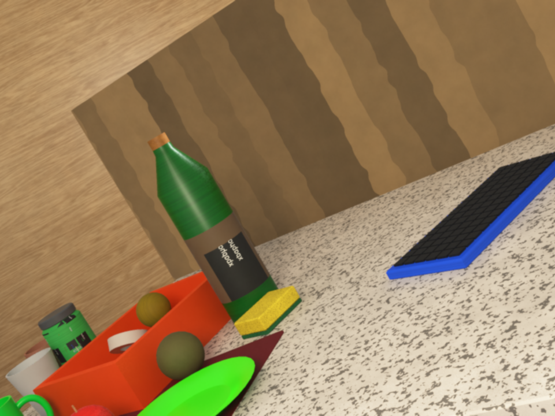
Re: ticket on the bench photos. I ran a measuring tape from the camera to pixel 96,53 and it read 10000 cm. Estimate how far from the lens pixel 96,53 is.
I think there's been a mix-up: it looks like 338 cm, not 10000 cm.

